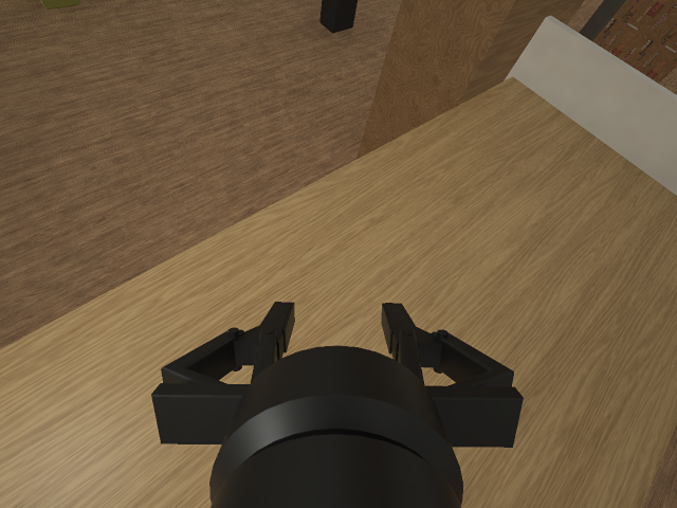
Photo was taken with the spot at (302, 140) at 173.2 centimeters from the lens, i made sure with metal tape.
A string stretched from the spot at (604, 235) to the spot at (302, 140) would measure 146.9 centimeters.
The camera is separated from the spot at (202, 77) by 183.8 centimeters.
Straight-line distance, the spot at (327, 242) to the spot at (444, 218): 22.3 centimeters.
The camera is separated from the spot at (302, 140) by 173.2 centimeters.
